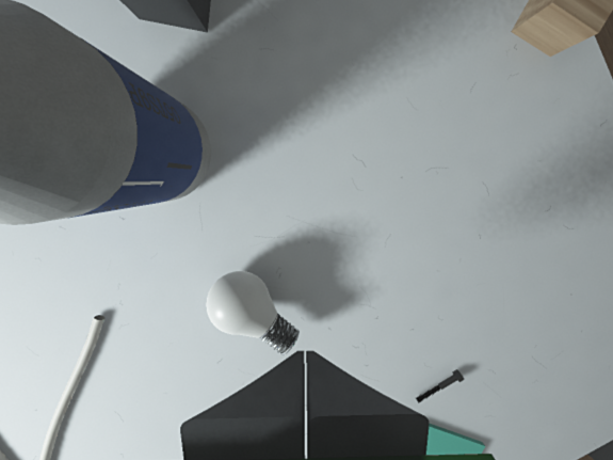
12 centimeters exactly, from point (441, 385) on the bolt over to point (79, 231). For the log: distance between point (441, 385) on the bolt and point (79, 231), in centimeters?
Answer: 12 centimeters.
